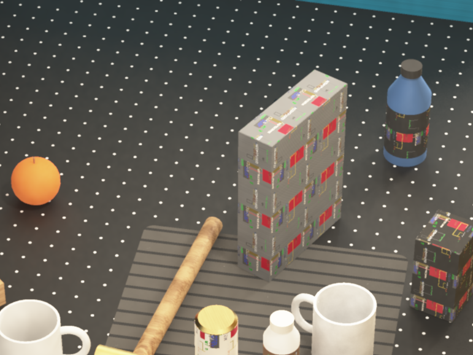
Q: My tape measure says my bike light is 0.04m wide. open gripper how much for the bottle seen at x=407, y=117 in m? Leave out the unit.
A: 0.06
